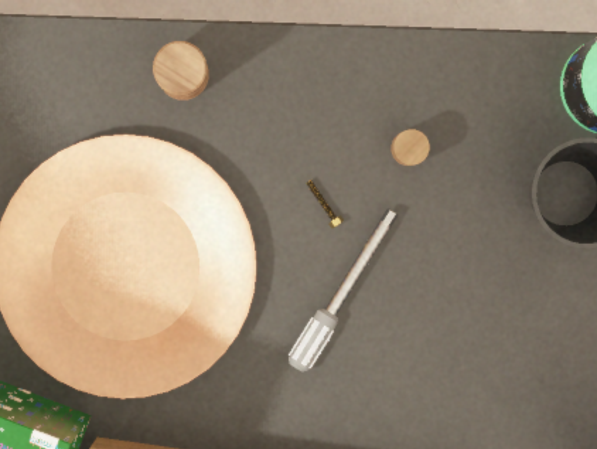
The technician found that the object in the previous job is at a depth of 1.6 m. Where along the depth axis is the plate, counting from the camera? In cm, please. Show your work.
Physical span ≈ 18.6 cm
Opposite edges: (31, 173), (216, 359)
Span in the image = √((216 − 31)² + (359 − 173)²) = 262 px
Focal length ≈ 2400 px
Distance = focal length × physical span / span in the image = 2400 × 18.6 / 262 = 170.4 cm
